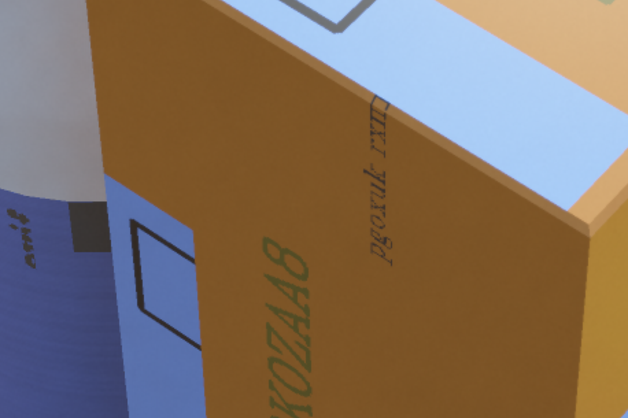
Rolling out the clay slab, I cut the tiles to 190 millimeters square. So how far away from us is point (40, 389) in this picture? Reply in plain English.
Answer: It's 497 millimeters away.
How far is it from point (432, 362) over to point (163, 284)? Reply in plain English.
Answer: 45 millimeters
